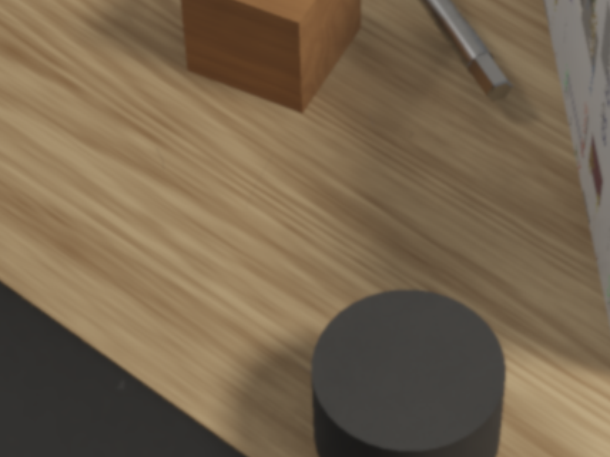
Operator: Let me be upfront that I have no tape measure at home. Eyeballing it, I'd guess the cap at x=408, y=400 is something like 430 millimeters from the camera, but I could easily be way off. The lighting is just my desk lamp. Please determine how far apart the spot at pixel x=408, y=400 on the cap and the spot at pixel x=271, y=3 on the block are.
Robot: 107 millimeters
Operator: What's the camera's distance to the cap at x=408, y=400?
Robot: 415 millimeters
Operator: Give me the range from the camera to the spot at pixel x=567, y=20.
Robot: 479 millimeters
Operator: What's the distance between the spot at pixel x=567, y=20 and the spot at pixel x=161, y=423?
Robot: 133 millimeters
